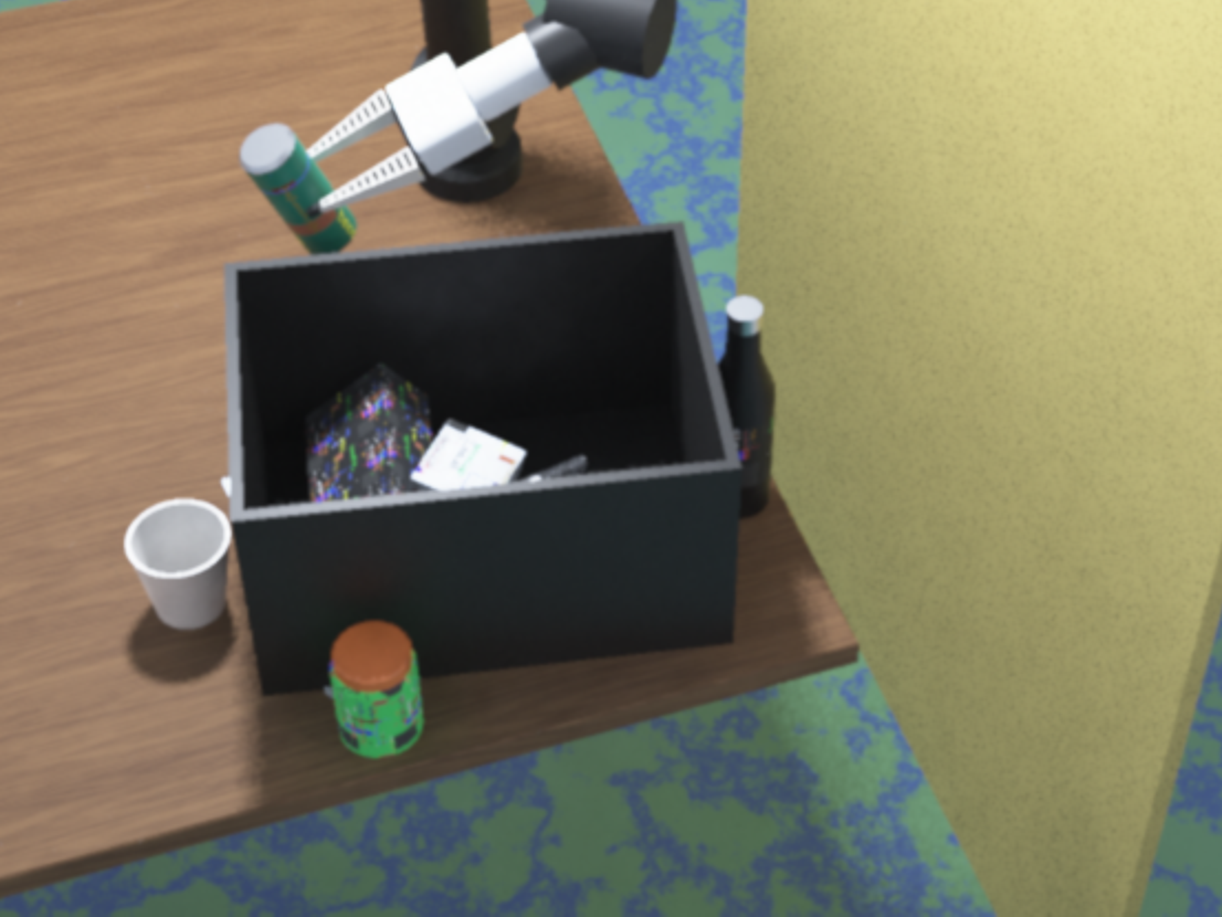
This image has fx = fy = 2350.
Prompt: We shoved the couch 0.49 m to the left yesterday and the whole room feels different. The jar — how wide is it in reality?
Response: 0.07 m

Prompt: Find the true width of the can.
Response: 0.05 m

